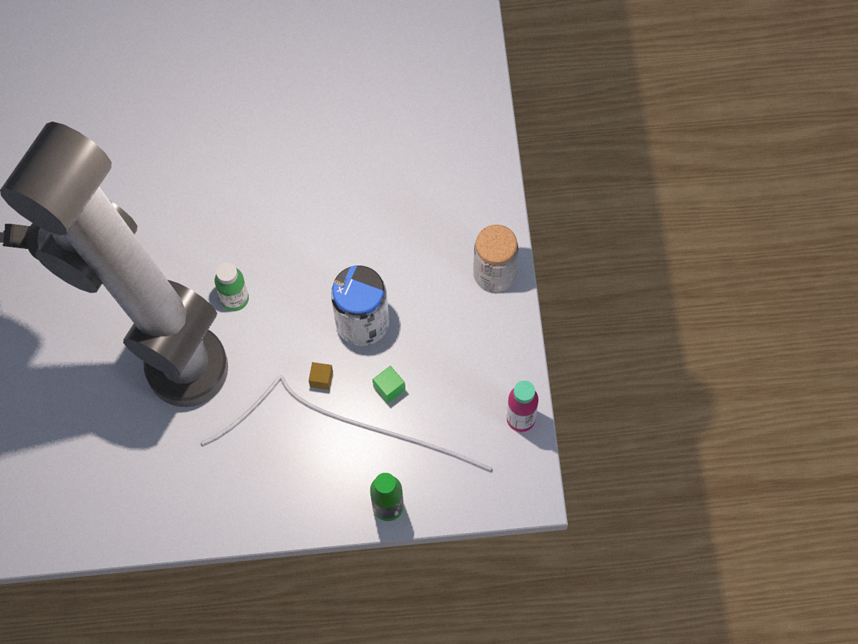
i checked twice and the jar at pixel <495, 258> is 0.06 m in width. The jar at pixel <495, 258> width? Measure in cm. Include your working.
Actual size ~ 6.0 cm (from the question)
No estimate is needed, so the answer is 6.0 cm.
